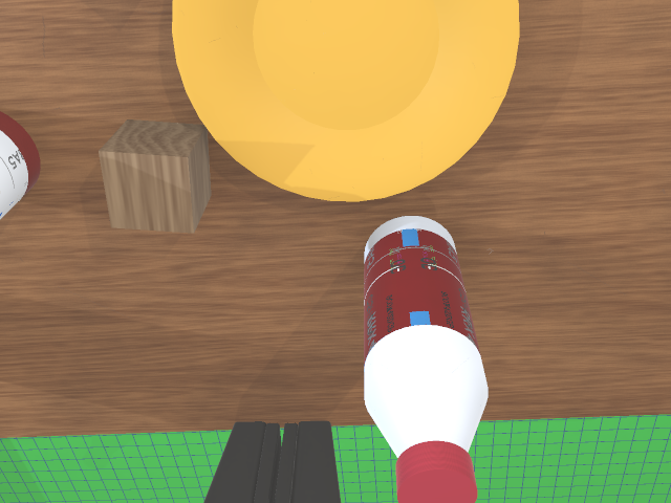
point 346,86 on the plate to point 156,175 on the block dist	10.3 cm
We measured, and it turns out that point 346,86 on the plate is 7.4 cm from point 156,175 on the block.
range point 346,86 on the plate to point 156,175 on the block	7.4 cm
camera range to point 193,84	21.4 cm
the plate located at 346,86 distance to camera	22.2 cm
